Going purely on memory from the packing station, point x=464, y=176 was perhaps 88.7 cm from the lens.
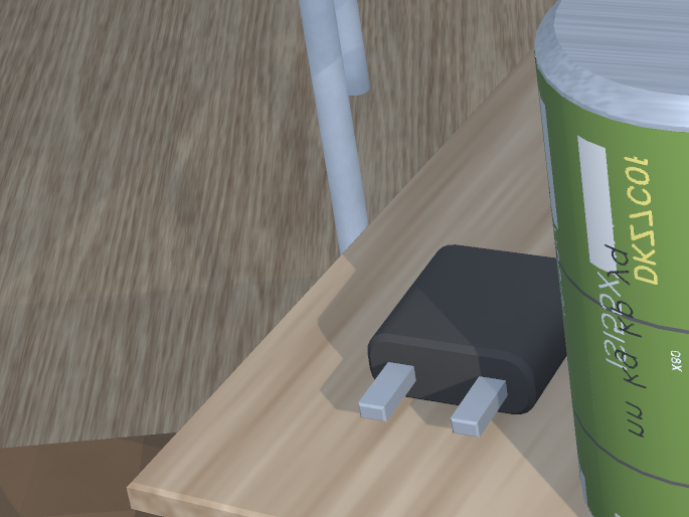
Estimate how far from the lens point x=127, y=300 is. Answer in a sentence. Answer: The distance between the lens and point x=127, y=300 is 220.5 cm.
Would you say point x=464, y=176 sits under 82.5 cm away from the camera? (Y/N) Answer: Y
